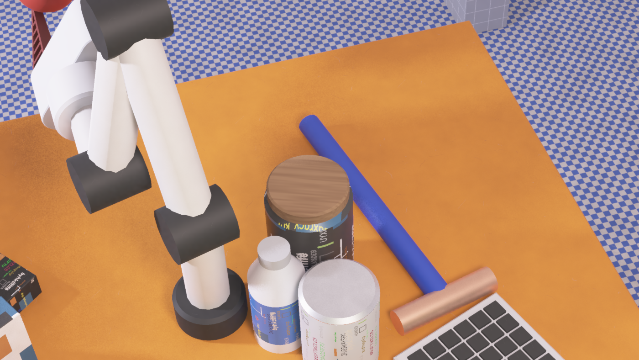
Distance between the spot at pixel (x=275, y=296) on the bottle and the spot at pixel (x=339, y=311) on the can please Approx. 6.8cm.
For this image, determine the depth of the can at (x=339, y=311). Approx. 100.1cm.
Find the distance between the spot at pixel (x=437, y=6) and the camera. Approx. 261cm.
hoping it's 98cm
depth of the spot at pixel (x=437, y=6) Approx. 261cm.
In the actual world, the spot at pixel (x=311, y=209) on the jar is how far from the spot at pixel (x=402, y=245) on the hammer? Approx. 15.4cm.
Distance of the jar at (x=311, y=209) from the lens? Approx. 104.1cm.
